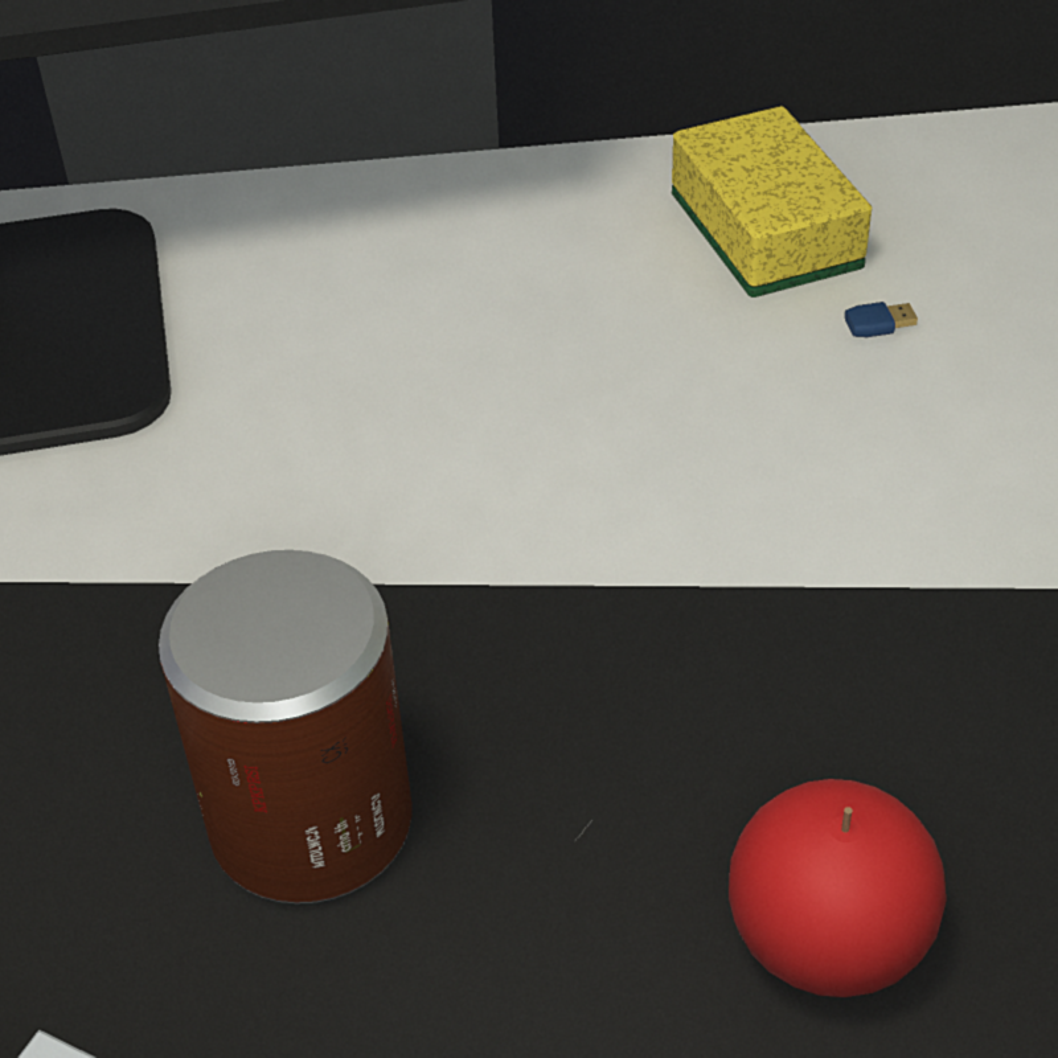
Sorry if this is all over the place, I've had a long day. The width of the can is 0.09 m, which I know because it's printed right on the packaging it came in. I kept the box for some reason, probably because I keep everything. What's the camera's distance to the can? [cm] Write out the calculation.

Real span: about 9.0 cm (as stated)
Edges: (186, 753), (397, 700)
Span in the image = sqrt((397 - 186)^2 + (753 - 700)^2) = 218 px
Focal length: about 1810 px
Distance from the camera = focal length * real span / span in the image = 1810 * 9.0 / 218 = 74.7 cm
